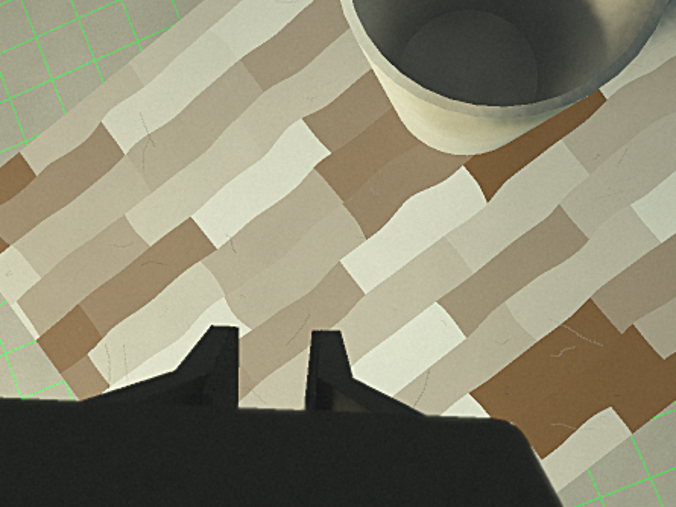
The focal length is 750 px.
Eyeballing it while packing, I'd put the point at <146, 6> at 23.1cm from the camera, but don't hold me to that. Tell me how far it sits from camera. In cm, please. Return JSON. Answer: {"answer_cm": 31.8}
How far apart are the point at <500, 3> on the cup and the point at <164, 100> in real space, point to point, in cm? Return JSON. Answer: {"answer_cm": 14.1}
